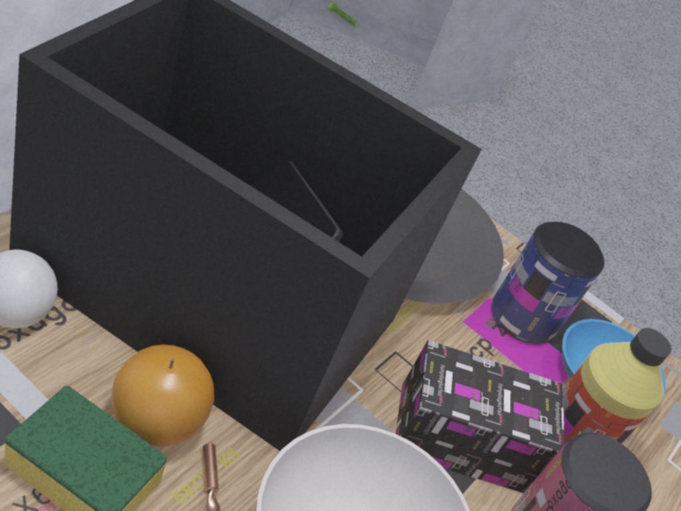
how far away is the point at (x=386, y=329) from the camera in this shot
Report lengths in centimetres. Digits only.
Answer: 86
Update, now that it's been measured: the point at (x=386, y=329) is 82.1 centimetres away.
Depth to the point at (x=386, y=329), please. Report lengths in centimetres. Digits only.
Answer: 82.1
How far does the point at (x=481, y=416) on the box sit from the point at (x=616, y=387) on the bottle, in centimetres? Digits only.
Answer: 11
